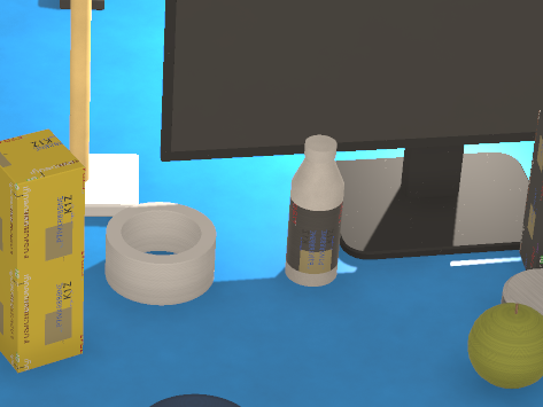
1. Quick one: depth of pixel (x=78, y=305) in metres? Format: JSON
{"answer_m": 2.15}
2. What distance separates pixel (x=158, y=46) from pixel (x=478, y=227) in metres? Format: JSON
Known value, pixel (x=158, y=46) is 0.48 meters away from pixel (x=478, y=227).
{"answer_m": 0.48}
